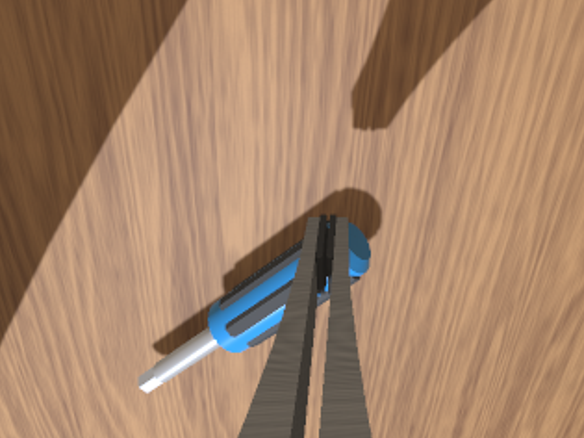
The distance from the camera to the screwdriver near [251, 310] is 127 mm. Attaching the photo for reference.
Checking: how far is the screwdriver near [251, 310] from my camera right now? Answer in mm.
Along the camera's viewing axis, the screwdriver near [251, 310] is 127 mm out.
